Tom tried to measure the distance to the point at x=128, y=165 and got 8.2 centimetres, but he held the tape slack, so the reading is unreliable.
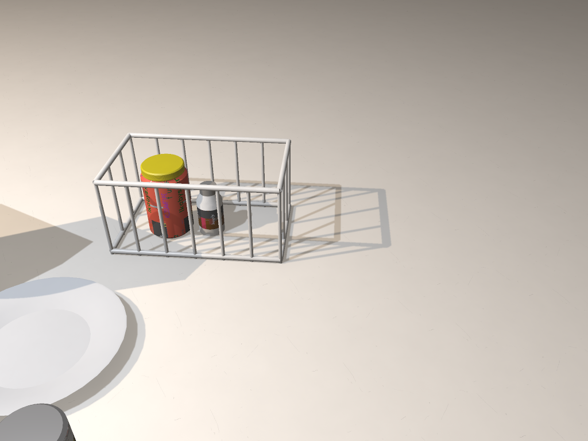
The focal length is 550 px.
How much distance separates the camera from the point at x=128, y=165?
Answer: 118.1 centimetres
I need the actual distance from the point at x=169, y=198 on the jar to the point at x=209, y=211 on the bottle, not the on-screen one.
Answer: 7.1 centimetres
